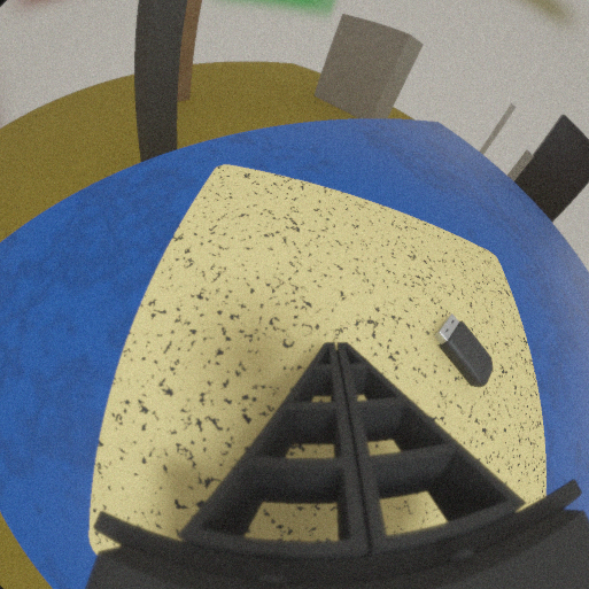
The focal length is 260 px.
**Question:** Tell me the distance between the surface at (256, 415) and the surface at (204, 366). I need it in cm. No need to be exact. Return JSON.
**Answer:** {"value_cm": 3}

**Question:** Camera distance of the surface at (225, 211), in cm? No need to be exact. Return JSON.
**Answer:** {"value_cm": 16}

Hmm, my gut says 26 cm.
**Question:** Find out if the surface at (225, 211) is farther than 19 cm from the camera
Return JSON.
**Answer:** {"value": false}

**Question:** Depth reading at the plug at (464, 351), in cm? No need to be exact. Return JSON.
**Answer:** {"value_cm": 13}

